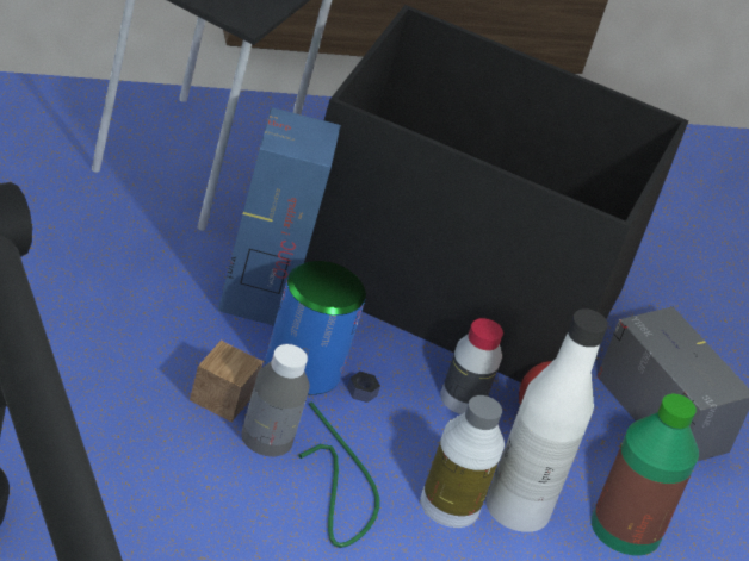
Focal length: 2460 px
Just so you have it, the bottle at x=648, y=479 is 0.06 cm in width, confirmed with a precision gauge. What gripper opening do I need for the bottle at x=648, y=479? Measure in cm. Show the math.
0.06 cm can't be right, so I'll go by the picture.
Depth ~ 216.7 cm
Opposite edges: (616, 459), (684, 488)
Apparent size = sqrt((684 - 616)**2 + (488 - 459)**2) = 74 px
Actual size = depth * apparent size / focal length = 216.7 * 74 / 2460 = 6.5 cm
